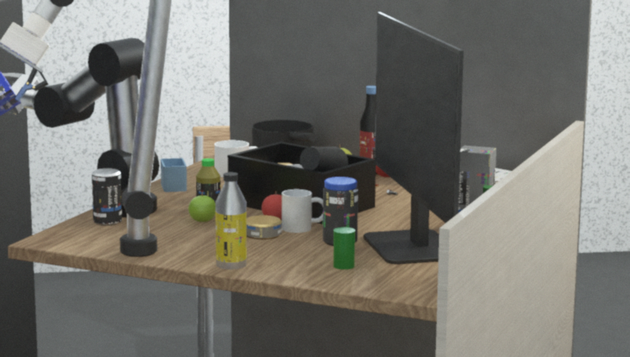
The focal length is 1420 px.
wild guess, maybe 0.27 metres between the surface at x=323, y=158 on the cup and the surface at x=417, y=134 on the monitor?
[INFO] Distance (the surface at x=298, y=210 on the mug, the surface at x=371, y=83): 0.77 metres
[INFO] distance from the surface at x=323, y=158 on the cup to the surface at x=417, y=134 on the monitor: 0.4 metres
